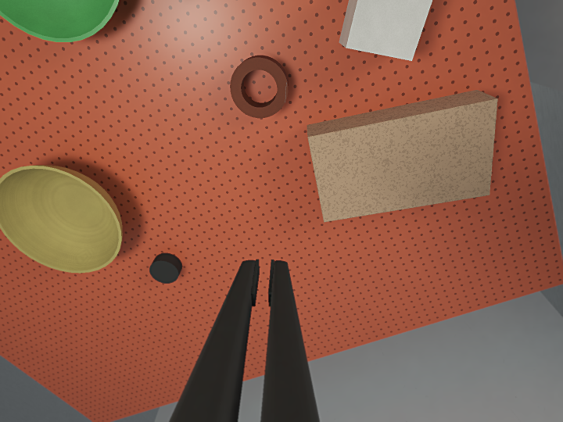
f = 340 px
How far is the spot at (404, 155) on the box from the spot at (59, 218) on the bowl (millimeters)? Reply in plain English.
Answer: Close to 383 mm.
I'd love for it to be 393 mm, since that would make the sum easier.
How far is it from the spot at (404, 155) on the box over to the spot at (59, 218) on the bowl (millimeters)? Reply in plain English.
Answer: 383 mm
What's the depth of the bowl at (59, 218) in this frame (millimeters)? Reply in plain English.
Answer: It's 399 mm away.
